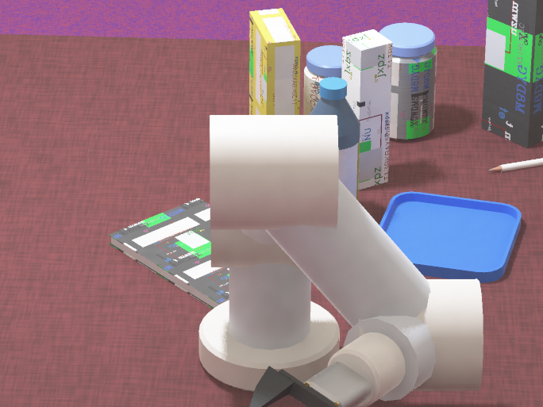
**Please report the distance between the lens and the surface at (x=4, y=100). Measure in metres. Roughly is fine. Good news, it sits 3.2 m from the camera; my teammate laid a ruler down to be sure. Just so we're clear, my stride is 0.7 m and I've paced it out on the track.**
3.2 m

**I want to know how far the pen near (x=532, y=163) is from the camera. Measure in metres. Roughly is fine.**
3.1 m

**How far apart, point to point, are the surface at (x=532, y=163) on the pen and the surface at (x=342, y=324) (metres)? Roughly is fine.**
0.4 m

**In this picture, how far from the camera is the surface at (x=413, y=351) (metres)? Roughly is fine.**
2.5 m

